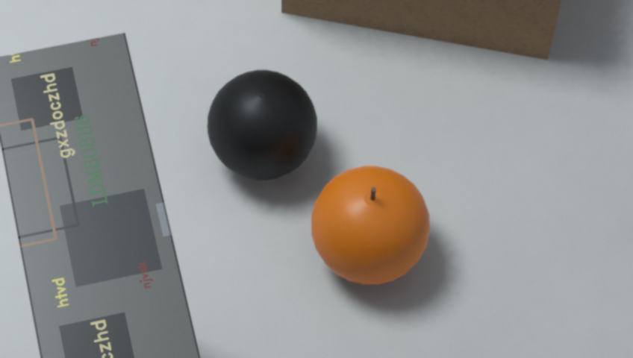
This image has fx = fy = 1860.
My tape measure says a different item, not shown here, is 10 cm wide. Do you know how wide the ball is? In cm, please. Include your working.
Distance from the camera ≈ 99.4 cm
Edge pixels: (207, 124), (316, 124)
Apparent size = 316 - 207 = 109 px
Physical size = distance from the camera × apparent size / focal length = 99.4 × 109 / 1860 = 5.8 cm
